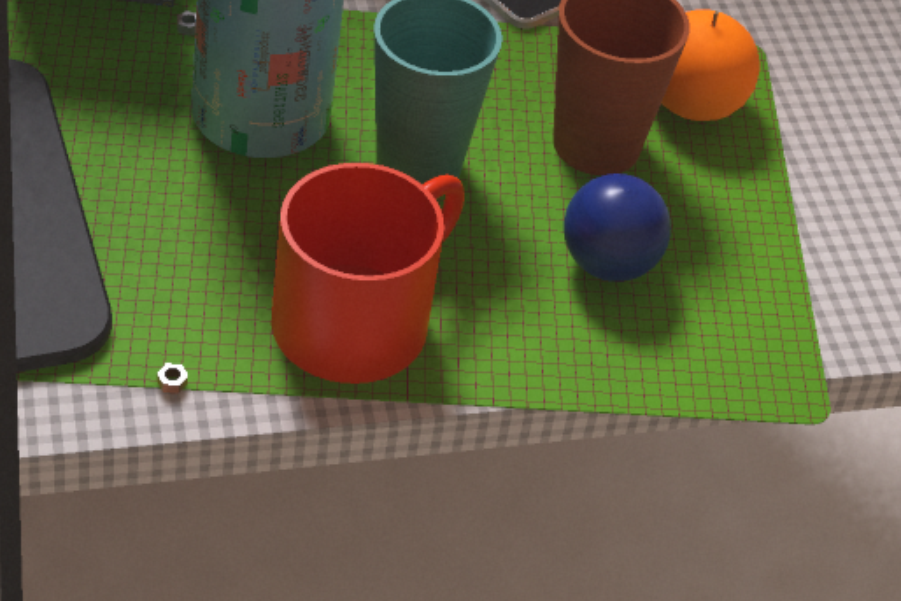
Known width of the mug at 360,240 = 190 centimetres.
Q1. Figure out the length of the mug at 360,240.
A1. 11 centimetres

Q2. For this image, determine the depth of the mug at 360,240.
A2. 113 centimetres

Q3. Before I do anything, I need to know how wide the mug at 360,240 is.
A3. Roughly 7.7 centimetres. The 190 centimetres figure must have the wrong number or unit.

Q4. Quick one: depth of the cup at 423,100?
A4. 113.6 centimetres

